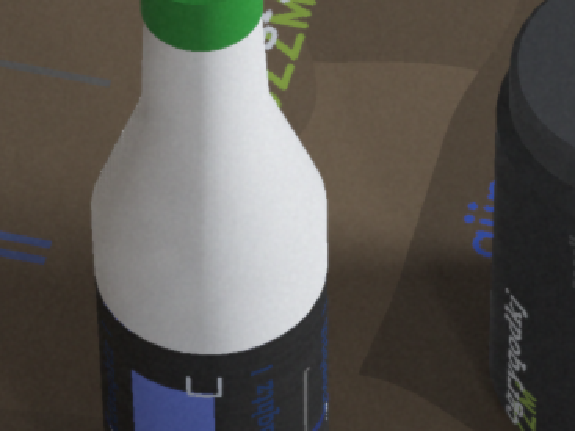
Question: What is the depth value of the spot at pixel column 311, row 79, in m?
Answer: 1.58

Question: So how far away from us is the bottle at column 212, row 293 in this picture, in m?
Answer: 1.35

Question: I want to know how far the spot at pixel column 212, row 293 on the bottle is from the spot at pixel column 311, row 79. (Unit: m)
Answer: 0.24

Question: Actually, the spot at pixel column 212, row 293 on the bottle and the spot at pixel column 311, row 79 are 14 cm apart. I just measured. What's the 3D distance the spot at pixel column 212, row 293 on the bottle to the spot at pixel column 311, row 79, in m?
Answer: 0.14

